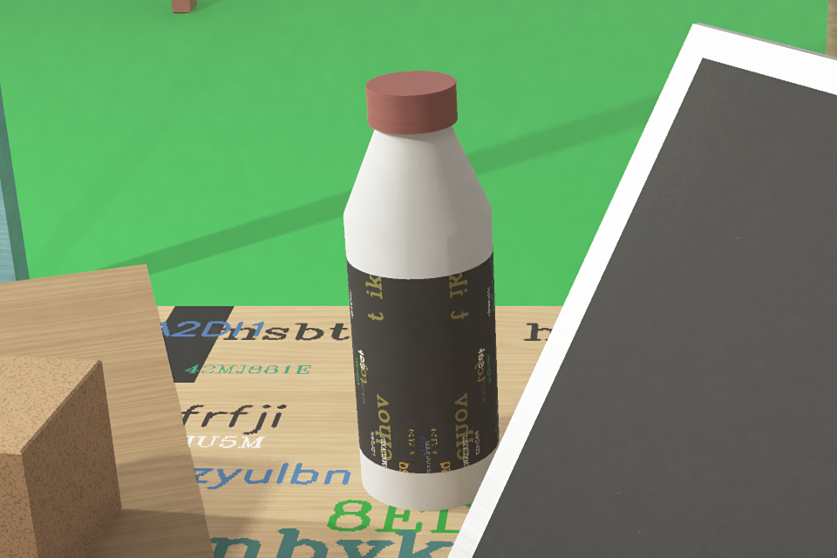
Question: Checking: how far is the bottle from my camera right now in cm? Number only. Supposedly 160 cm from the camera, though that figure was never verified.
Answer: 54

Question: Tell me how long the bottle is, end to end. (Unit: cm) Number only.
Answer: 15

